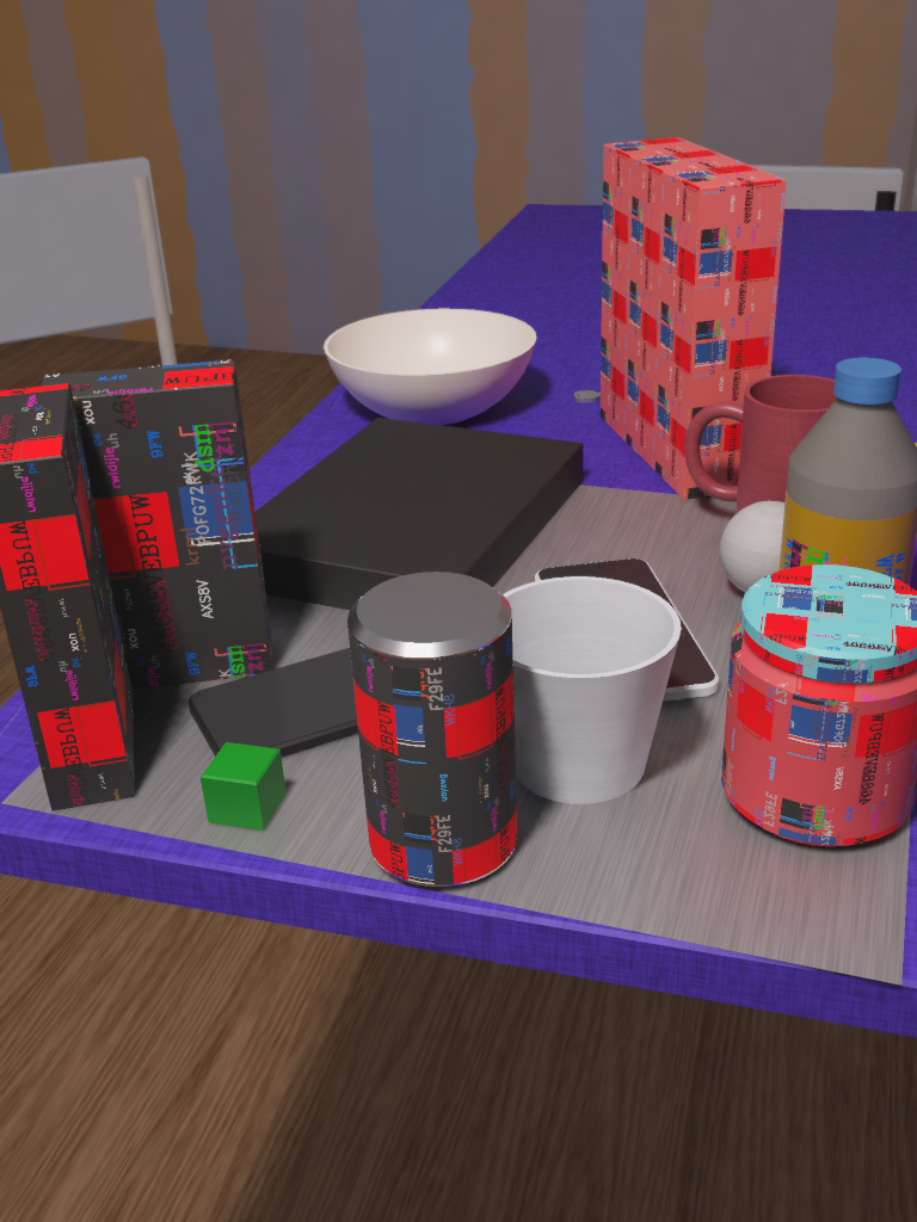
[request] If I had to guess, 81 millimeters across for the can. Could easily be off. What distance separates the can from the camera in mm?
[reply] The depth is 499 millimeters.
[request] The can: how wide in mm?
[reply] 64 millimeters, roughly.
